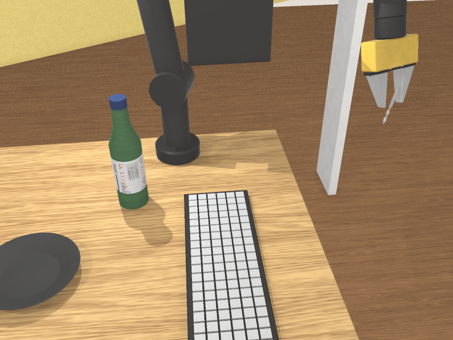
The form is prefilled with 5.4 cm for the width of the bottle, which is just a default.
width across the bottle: 5.8 cm
